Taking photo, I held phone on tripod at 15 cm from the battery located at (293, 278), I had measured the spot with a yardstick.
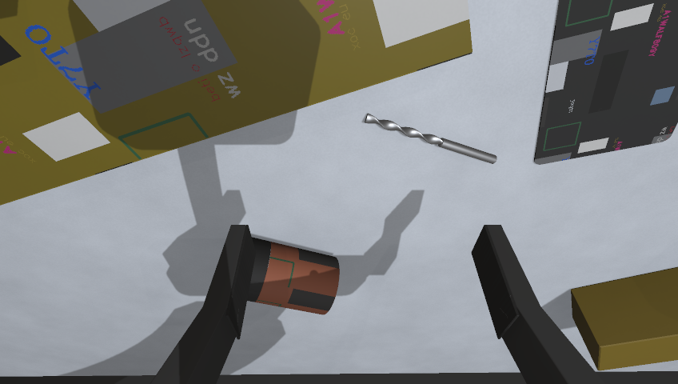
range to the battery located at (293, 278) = 15 cm
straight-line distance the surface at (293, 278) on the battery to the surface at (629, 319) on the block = 17 cm
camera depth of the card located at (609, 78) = 11 cm
